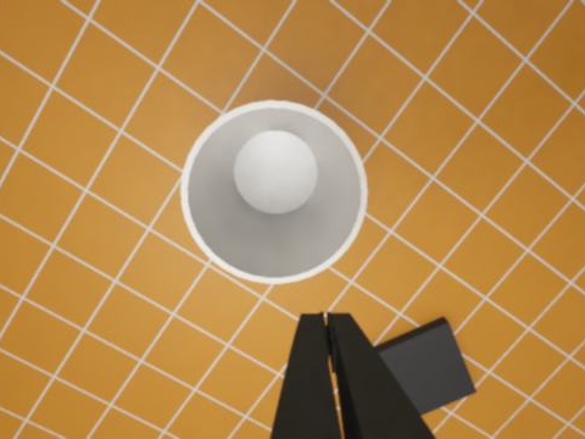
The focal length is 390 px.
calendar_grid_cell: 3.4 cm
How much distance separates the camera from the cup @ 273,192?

27.2 cm

